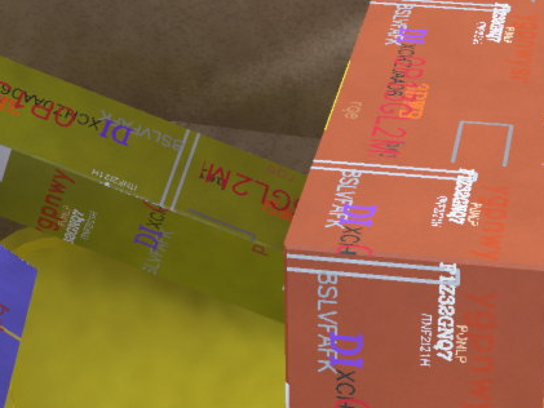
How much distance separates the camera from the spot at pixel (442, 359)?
38.9 centimetres.
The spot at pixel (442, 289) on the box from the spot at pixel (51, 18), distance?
40.7 centimetres.
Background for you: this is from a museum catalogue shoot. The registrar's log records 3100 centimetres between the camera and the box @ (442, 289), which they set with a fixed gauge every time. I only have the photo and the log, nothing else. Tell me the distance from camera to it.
Roughly 38.1 centimetres. The 3100 centimetres figure must have the wrong number or unit.
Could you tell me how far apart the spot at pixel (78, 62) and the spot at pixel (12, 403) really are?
14.9 centimetres.
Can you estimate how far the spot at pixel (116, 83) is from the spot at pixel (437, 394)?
41.9 centimetres.
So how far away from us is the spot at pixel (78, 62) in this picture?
78.1 centimetres.
